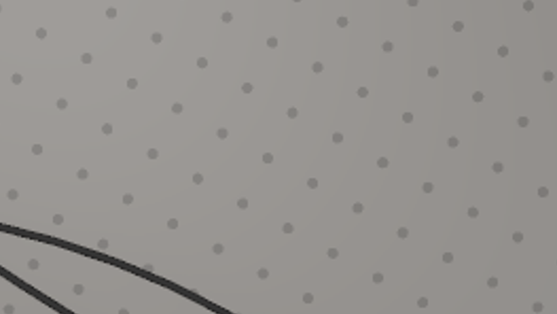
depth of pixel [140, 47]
Relative to the camera, pixel [140, 47] sits at a depth of 385 mm.
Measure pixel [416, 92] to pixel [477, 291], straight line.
Measured point to point, pixel [416, 92] and pixel [477, 291] are 95 mm apart.
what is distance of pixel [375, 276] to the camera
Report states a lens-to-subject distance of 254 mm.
Pixel [375, 276] is at a depth of 254 mm.
